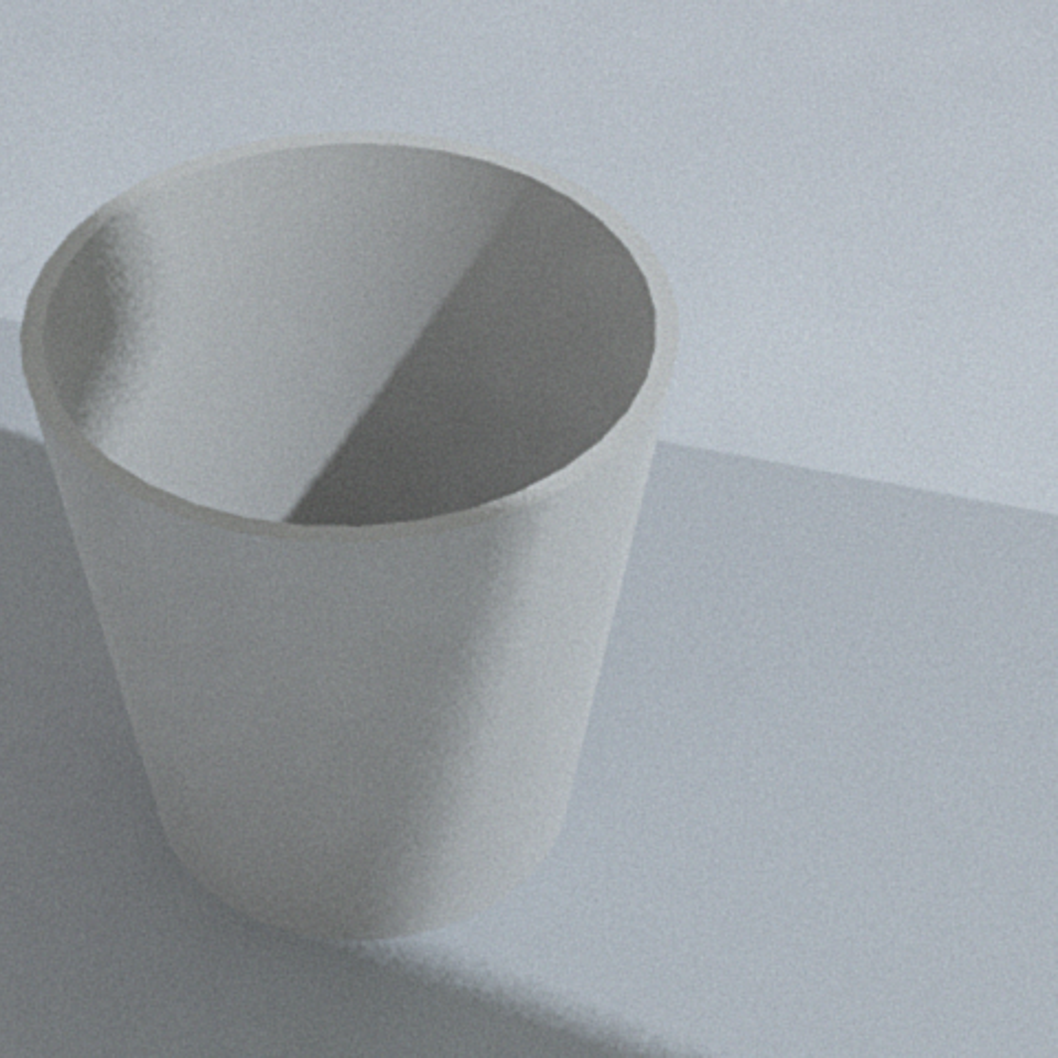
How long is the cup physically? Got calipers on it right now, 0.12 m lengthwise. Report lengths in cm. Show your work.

Real span ≈ 12.0 cm (given)
Answer: 12.0 cm
